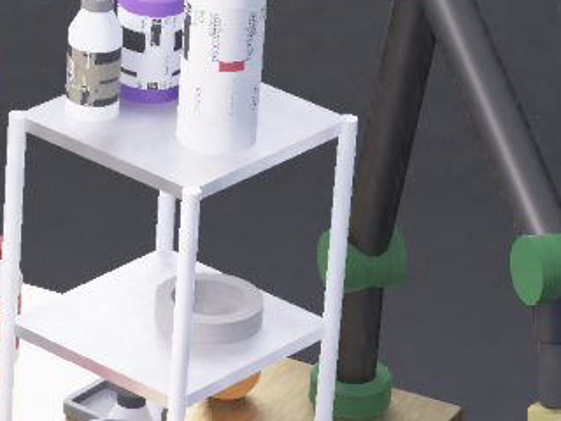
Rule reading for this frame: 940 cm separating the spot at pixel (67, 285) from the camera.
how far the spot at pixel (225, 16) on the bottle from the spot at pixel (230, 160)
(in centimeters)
20 centimeters.
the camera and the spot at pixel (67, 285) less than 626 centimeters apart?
No.
